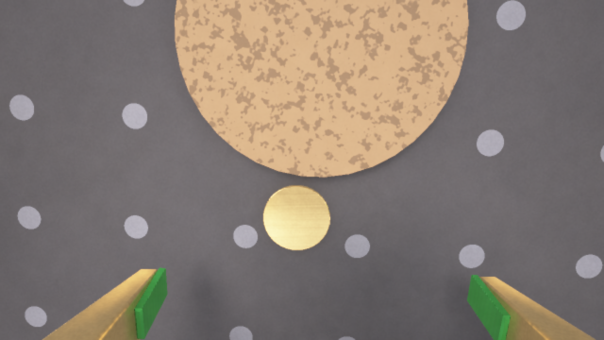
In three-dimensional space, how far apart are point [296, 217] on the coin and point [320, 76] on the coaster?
Around 48 mm.
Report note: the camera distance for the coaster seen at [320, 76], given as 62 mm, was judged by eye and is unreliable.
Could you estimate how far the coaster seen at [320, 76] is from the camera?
Around 128 mm.
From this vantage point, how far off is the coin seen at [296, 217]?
Around 140 mm.
